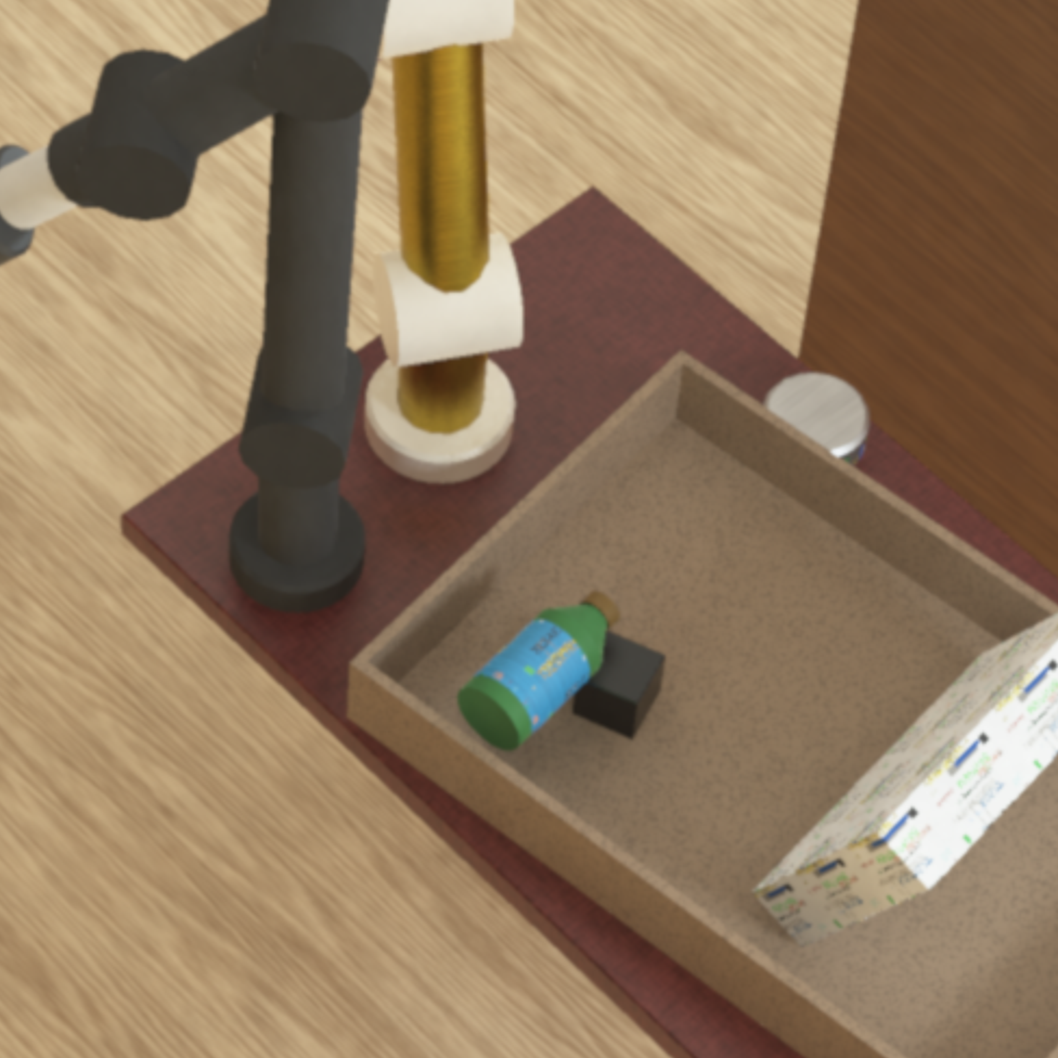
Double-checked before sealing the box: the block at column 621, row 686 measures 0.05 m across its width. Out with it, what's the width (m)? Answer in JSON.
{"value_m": 0.05}

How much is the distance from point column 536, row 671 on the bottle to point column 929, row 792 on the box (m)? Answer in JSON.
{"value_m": 0.33}

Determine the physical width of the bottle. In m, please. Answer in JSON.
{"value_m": 0.06}

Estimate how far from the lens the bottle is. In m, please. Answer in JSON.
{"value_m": 3.57}

